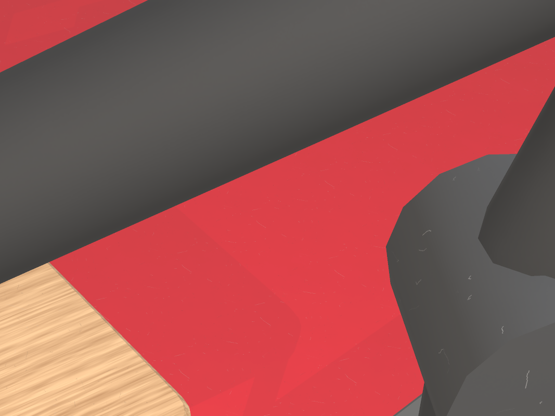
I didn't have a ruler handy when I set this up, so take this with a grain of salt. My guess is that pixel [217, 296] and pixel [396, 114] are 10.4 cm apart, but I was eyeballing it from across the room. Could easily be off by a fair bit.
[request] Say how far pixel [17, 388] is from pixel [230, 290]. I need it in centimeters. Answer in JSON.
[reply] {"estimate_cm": 86.4}
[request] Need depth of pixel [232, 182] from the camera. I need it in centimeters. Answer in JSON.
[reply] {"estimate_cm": 239.8}
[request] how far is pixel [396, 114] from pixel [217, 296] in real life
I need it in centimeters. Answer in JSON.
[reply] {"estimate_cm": 59.8}
